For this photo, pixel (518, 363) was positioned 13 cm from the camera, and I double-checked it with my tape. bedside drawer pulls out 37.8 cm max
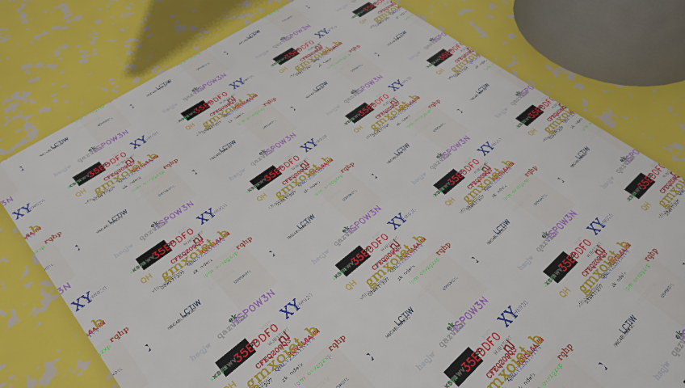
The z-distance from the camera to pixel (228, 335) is 13.6 cm.
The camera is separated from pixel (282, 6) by 21.7 cm.
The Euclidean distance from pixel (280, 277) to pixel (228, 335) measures 2 cm.
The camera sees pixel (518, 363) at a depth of 13 cm.
